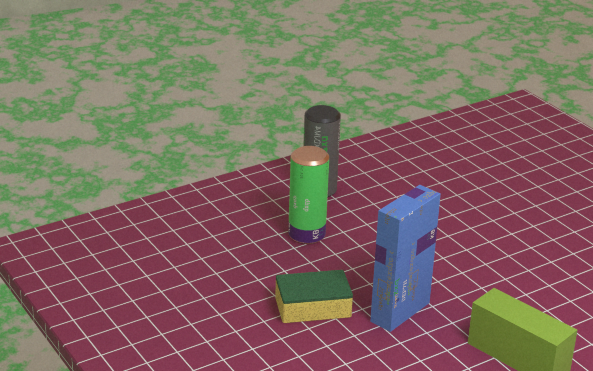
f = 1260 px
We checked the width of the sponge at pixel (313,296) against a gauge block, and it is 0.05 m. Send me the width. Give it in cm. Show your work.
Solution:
Physical span ~ 5.0 cm, as given
Answer: 5.0 cm
